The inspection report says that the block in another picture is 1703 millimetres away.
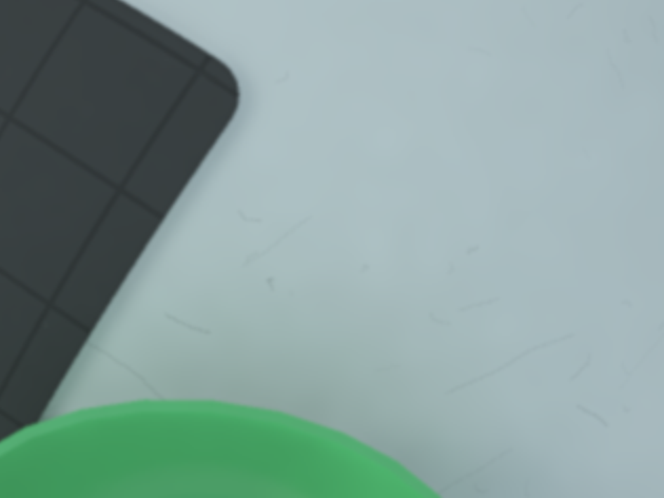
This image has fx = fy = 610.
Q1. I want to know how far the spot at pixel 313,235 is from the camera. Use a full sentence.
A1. The range from the camera to the spot at pixel 313,235 is 191 millimetres.

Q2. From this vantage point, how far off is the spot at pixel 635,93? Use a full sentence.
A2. The distance between the lens and the spot at pixel 635,93 is 199 millimetres.

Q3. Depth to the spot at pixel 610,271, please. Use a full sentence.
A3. The distance between the lens and the spot at pixel 610,271 is 205 millimetres.

